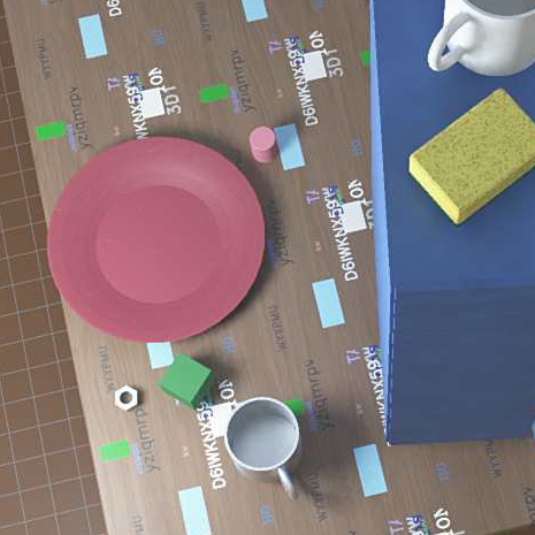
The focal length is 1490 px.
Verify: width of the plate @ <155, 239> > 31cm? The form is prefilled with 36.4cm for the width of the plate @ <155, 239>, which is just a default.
No
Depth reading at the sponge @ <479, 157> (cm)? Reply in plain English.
The sponge @ <479, 157> sits 117cm from the camera.
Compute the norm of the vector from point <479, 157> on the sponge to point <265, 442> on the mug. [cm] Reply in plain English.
Straight-line distance, point <479, 157> on the sponge to point <265, 442> on the mug: 68.8cm.
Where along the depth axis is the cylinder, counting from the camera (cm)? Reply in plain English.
The cylinder sits 183.4cm from the camera.
